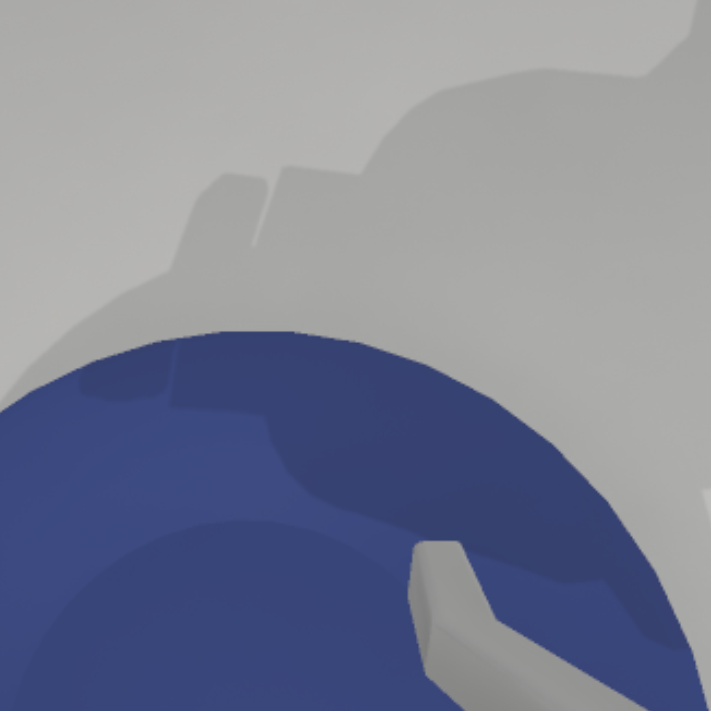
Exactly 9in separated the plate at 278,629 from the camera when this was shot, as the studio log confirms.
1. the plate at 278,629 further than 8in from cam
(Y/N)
Y.
